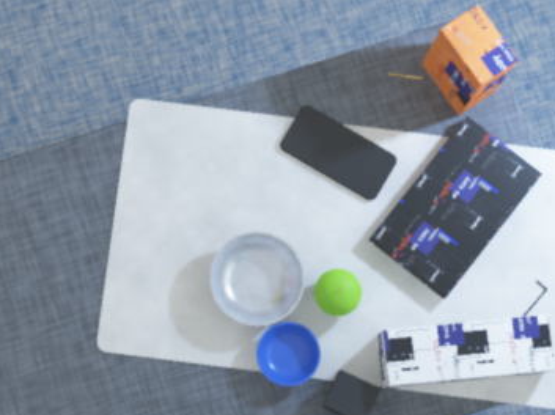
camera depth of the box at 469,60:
1.97 m
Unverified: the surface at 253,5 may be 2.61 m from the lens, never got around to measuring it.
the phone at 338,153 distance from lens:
2.11 m
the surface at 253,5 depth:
2.78 m
